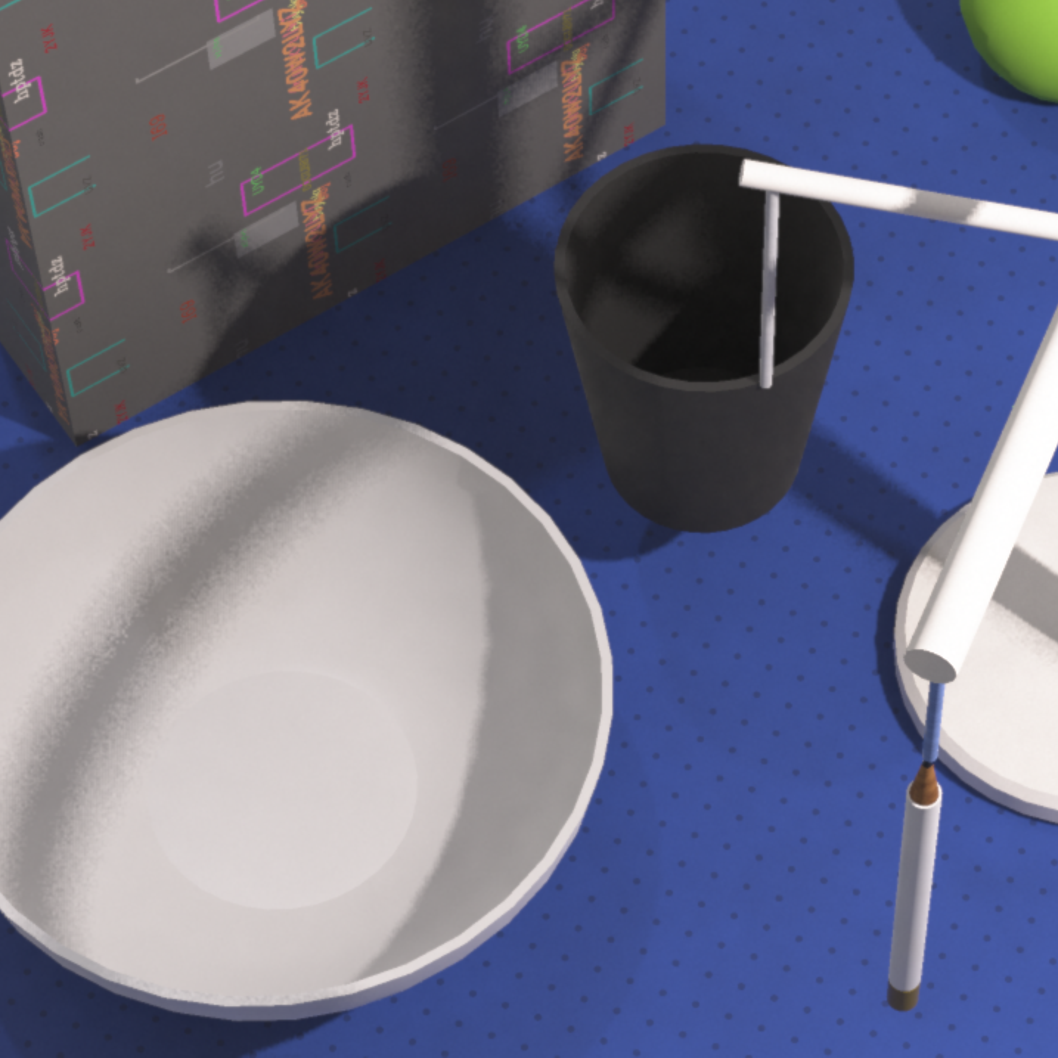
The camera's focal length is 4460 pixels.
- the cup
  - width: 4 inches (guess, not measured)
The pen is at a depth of 44 inches.
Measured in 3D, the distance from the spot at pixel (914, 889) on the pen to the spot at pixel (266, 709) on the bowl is 11 inches.
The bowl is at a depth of 53 inches.
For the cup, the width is 3 inches.
